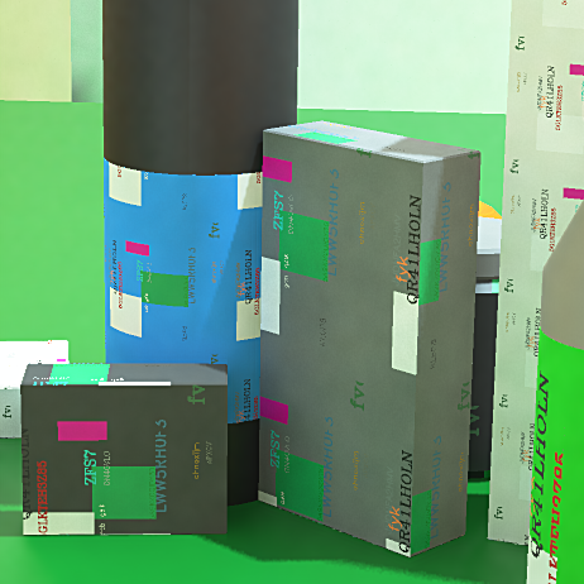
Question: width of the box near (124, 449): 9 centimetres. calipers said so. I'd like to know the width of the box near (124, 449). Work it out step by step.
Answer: Physical size = 9.0 cm, as given
So the width is 9.0 cm.
